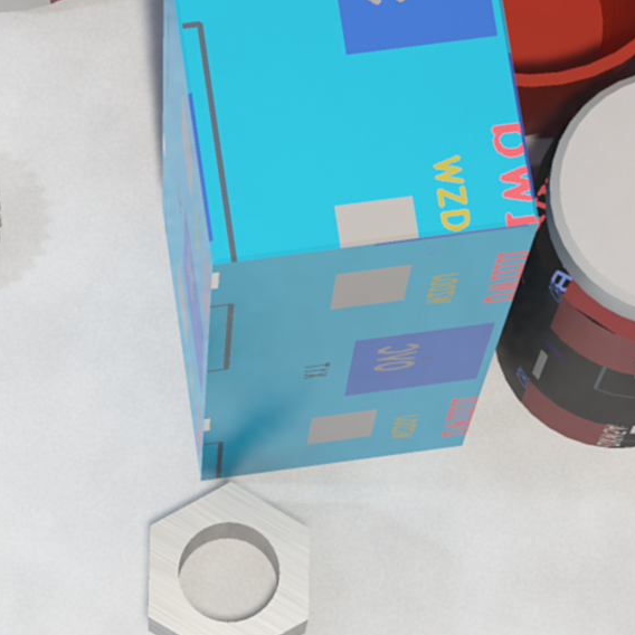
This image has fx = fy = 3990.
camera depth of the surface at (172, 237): 96.5 cm.
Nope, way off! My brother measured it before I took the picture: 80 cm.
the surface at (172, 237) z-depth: 80 cm.
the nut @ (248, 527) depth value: 80.2 cm.
